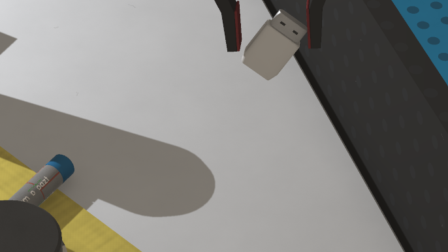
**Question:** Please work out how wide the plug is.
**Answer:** around 2.4 centimetres

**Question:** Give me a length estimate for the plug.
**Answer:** around 3.9 centimetres

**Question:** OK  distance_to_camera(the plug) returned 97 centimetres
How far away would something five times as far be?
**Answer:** 485 centimetres

